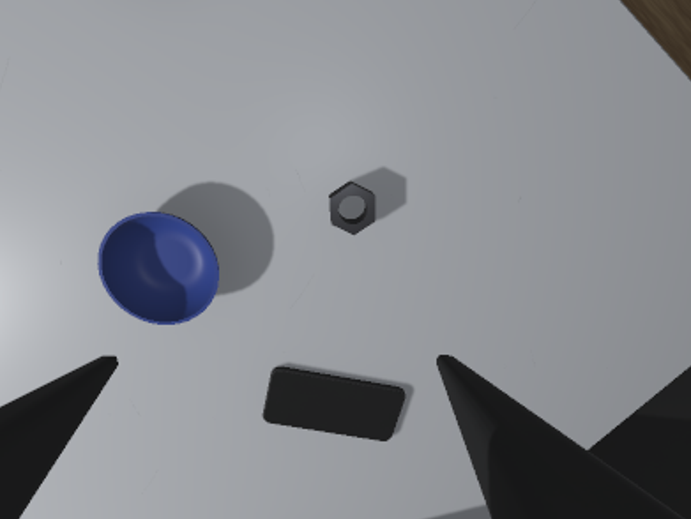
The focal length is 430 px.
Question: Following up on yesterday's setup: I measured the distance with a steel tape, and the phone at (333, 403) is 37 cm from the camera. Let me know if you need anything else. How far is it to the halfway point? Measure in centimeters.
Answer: 18.5 cm.

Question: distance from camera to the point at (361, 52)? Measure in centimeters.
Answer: 29.5 cm.

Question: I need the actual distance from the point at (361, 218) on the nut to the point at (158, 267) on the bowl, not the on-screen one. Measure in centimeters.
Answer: 16 cm.

